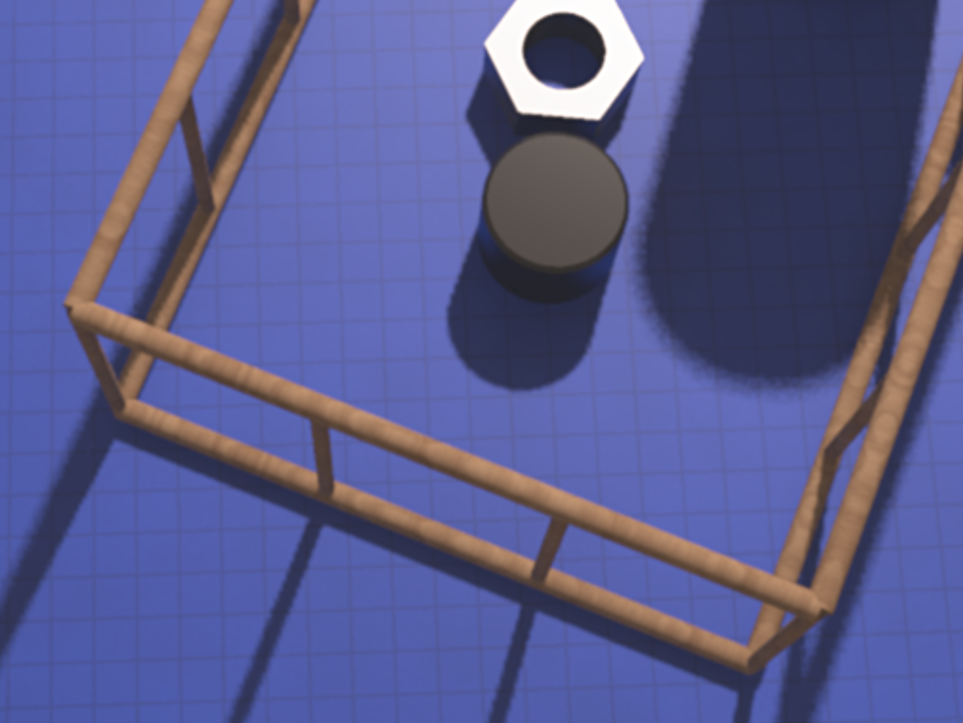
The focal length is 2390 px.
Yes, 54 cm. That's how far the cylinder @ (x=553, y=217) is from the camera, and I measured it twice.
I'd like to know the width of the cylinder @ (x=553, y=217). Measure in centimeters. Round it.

3 cm

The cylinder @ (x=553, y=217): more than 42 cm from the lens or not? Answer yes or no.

yes

